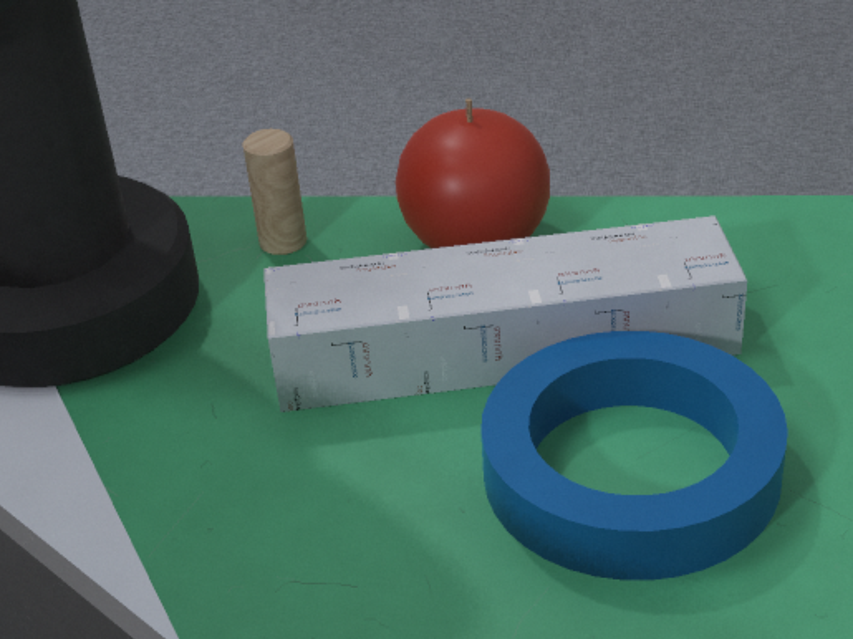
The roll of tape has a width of 106 mm.
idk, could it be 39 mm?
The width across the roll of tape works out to 106 mm.
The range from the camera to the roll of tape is 496 mm.
